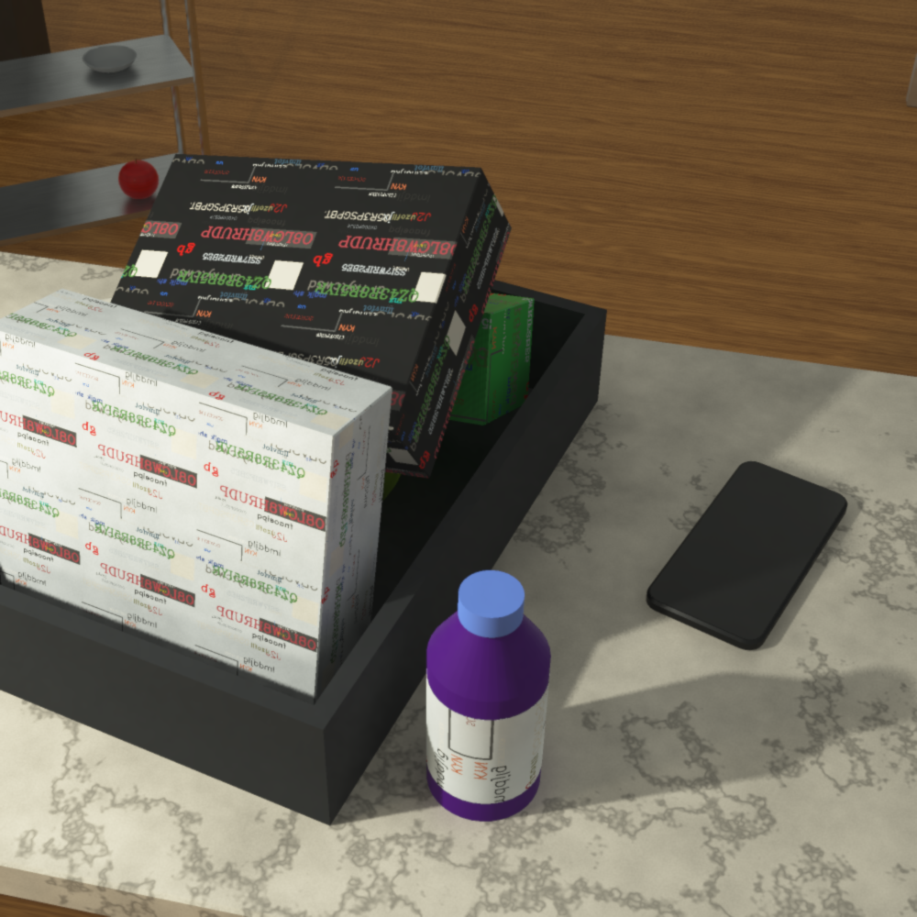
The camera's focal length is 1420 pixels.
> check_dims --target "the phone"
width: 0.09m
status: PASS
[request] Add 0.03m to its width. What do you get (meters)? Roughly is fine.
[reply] 0.12
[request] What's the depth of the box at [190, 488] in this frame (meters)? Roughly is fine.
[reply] 0.85
